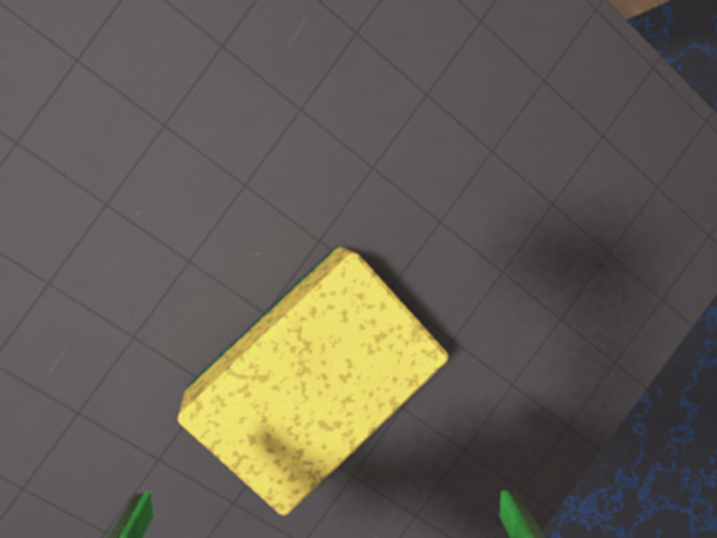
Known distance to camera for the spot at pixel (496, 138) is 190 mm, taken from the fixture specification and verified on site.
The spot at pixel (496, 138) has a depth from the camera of 190 mm.
